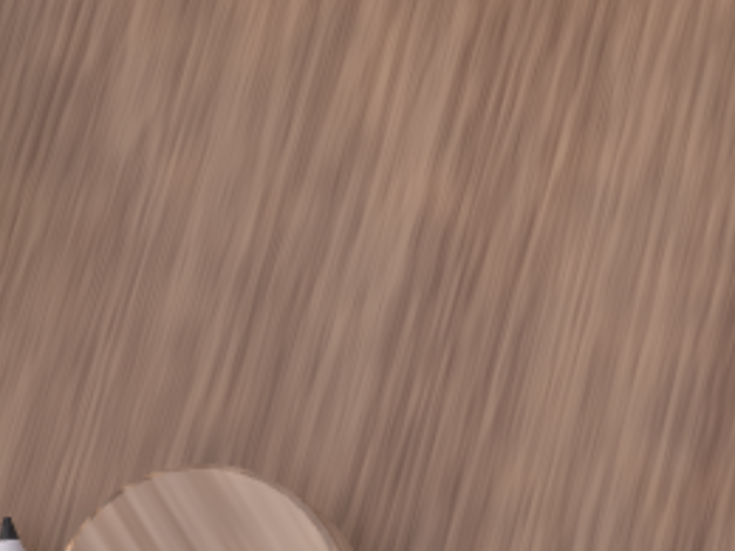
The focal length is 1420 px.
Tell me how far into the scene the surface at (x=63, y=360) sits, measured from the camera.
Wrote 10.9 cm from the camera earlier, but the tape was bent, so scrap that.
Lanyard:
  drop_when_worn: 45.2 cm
22.2 cm
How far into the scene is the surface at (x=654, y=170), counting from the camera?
21.7 cm
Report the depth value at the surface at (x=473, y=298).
21.6 cm
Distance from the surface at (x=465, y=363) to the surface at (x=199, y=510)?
4.7 cm
